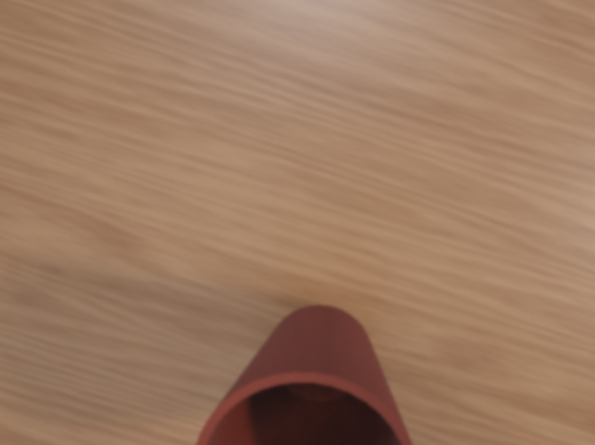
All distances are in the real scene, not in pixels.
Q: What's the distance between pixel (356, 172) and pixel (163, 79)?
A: 91 mm.
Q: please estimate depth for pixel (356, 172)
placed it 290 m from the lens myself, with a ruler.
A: It looks closer to 290 mm, so I'd double-check that 290 m.
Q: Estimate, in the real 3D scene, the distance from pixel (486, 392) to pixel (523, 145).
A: 111 mm.
